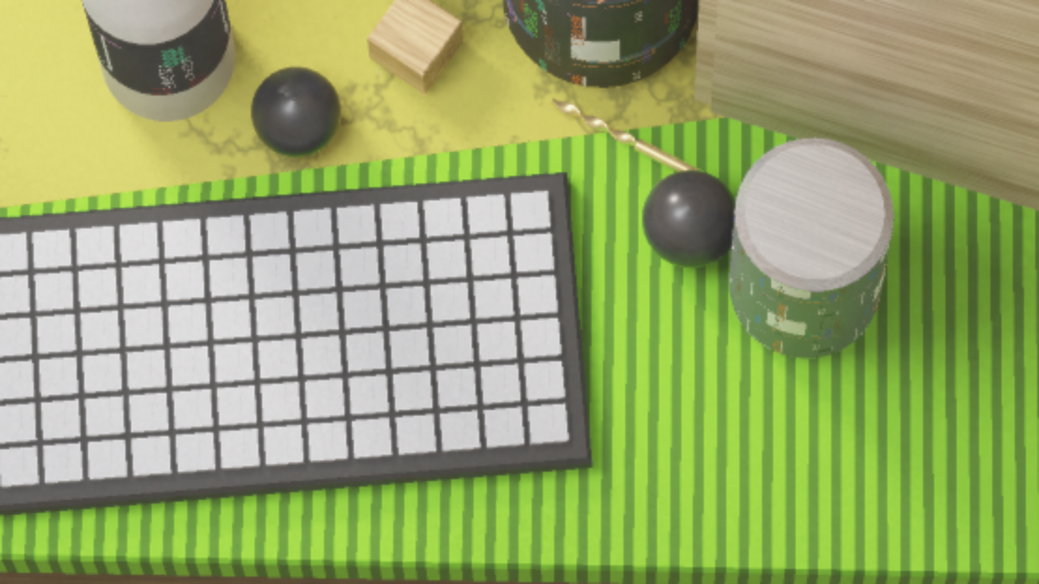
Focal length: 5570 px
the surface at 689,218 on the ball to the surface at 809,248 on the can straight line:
0.3 ft.
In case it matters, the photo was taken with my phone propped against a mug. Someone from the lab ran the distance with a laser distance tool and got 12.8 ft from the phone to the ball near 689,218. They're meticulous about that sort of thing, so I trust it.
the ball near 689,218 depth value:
12.8 ft.
